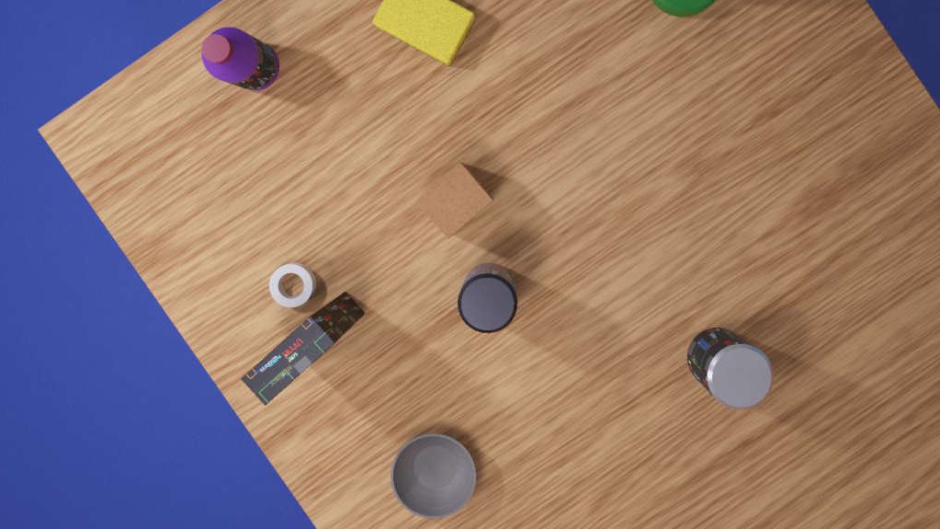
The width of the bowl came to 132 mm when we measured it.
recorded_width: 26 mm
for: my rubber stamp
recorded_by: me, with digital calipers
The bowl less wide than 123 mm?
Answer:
No.
